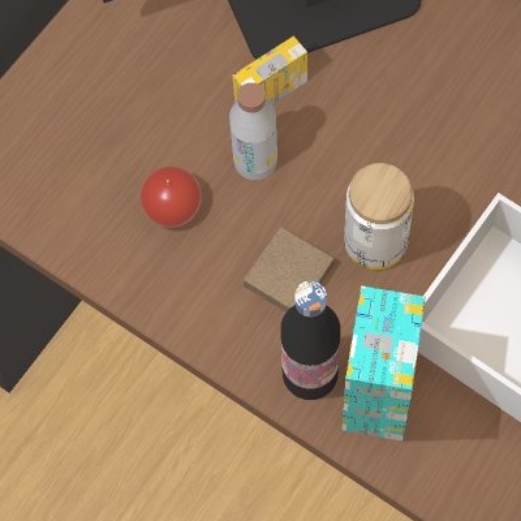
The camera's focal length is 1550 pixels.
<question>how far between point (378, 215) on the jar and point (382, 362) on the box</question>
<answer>17 cm</answer>
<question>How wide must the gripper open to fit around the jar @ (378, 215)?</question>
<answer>7 cm</answer>
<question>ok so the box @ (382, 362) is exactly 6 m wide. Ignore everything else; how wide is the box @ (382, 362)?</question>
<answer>That 6 m doesn't fit this picture. I'd estimate 6 cm.</answer>
